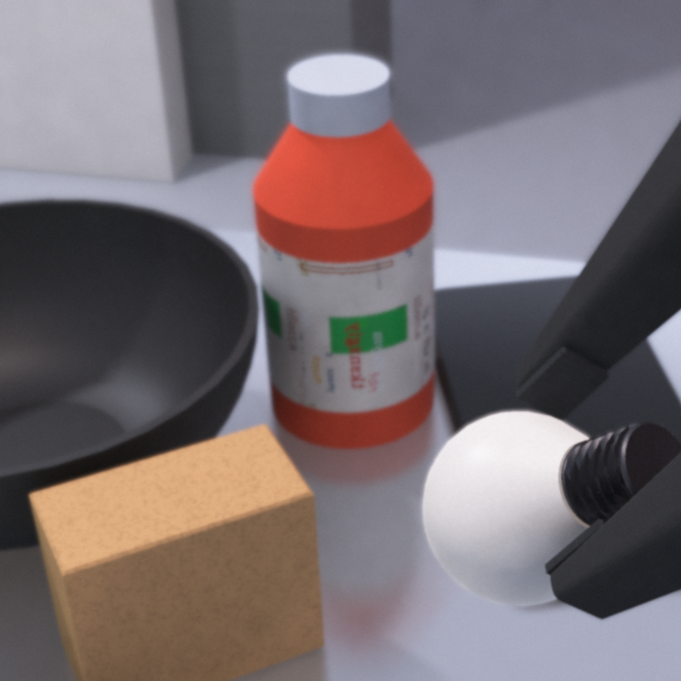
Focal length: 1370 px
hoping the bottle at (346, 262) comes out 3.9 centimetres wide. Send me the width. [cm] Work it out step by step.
Distance from the camera ≈ 42.1 cm
Opposite edges: (257, 251), (434, 251)
Apparent size = 434 - 257 = 177 px
True size = distance from the camera × apparent size / focal length = 42.1 × 177 / 1370 = 5.4 cm
